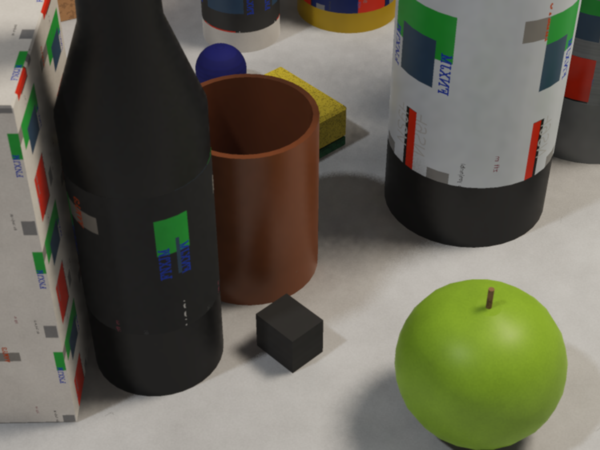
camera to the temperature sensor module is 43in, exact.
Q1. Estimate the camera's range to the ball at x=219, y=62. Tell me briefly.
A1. Somewhere near 26in.

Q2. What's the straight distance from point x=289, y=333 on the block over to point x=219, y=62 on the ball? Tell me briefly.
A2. About 9in, straight-line.

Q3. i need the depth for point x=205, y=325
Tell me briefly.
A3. 19in from the camera.

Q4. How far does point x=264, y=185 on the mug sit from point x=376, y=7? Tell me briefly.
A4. 11in or so.

